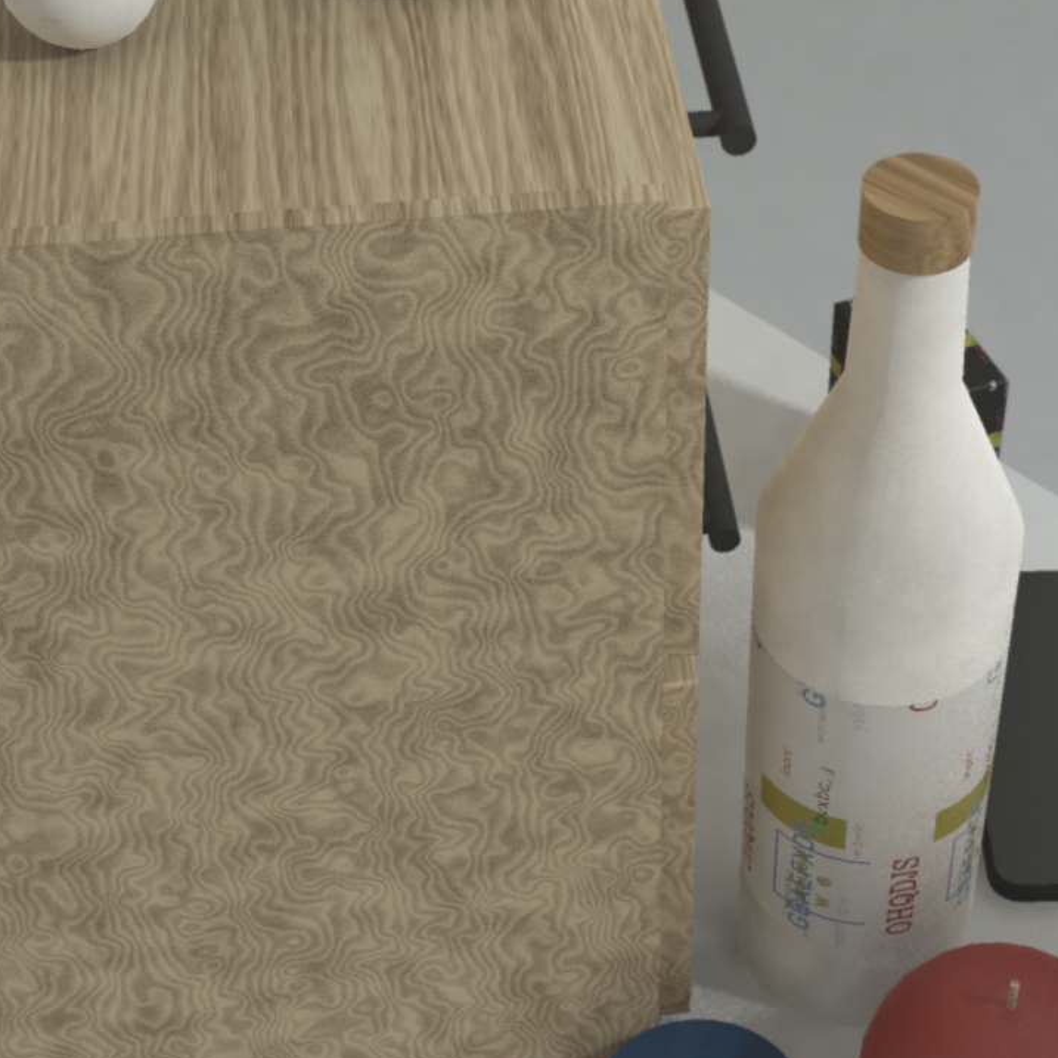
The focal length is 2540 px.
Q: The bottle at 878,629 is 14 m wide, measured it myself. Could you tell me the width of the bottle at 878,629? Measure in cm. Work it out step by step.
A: 14 m can't be right, so I'll go by the picture.
Depth ≈ 71.5 cm
Edge pixels: (753, 582), (1014, 597)
Size in the image = √((1014 − 753)² + (597 − 582)²) = 261 px
Real size = depth × size in the image ÷ focal length = 71.5 × 261 ÷ 2540 = 7.3 cm
